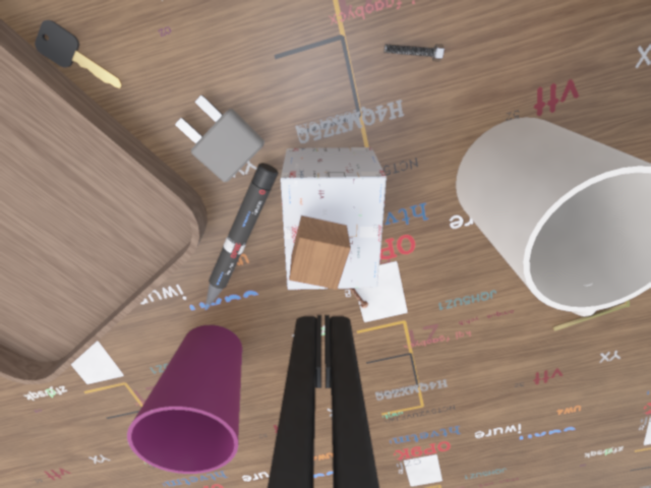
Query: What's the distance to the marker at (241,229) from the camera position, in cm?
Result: approximately 30.3 cm
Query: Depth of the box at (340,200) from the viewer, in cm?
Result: approximately 24 cm
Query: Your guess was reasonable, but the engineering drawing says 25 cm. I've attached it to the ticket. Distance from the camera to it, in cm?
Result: 25 cm
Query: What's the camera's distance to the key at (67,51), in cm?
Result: approximately 26.1 cm
